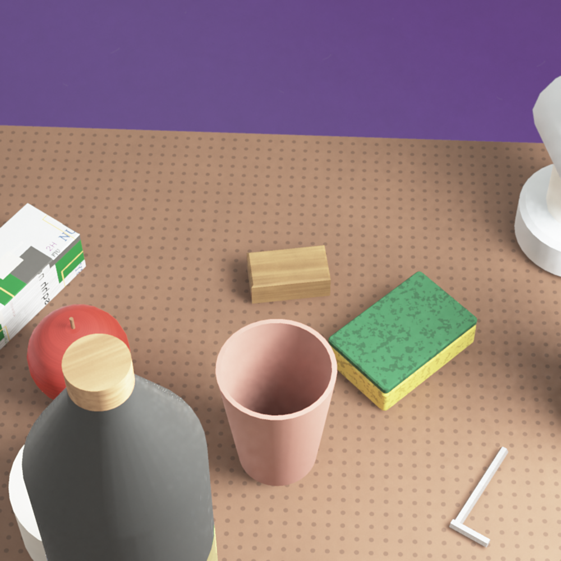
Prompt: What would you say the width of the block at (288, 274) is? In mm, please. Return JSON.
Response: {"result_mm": 36}

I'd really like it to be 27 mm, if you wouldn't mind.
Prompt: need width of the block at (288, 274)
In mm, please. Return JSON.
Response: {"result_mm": 36}

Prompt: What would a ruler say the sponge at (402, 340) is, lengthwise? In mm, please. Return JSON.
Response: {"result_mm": 92}

